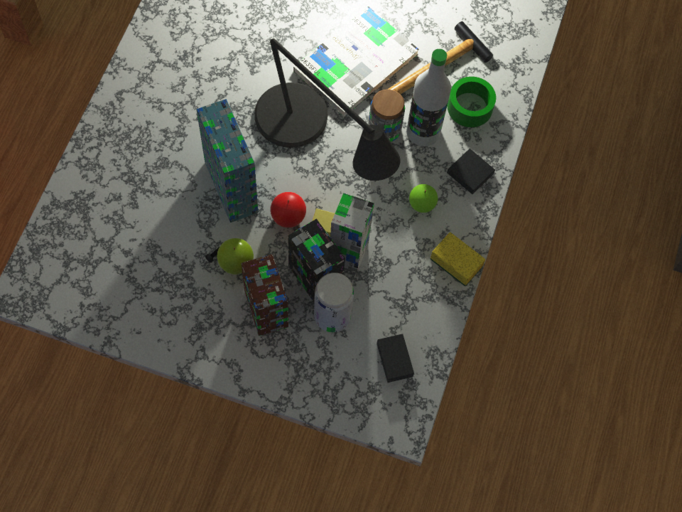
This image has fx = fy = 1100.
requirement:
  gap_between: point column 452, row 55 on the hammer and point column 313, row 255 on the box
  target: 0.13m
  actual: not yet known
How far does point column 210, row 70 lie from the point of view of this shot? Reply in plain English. The z-distance from the camera to point column 210, row 70 is 2.49m.
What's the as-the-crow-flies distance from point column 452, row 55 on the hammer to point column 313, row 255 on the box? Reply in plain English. The direct distance between point column 452, row 55 on the hammer and point column 313, row 255 on the box works out to 0.65m.
